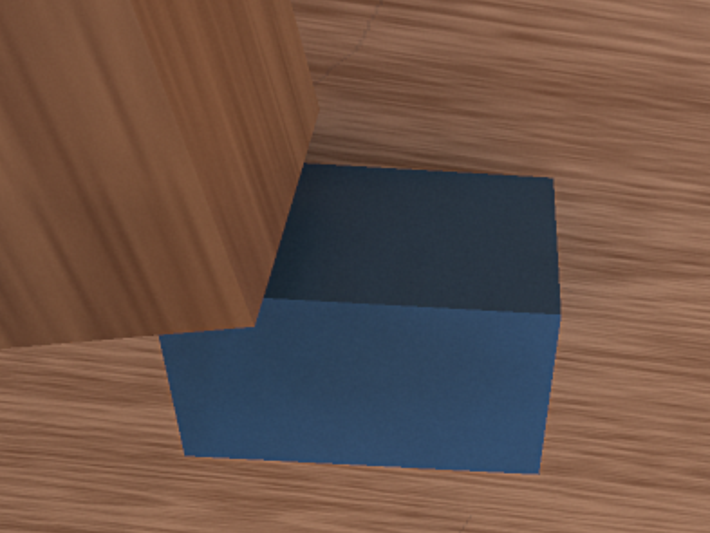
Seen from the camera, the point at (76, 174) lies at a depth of 10 centimetres.
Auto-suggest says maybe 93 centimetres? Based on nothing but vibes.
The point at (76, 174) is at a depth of 10 centimetres.
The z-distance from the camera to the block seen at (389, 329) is 13 centimetres.
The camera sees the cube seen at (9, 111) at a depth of 10 centimetres.
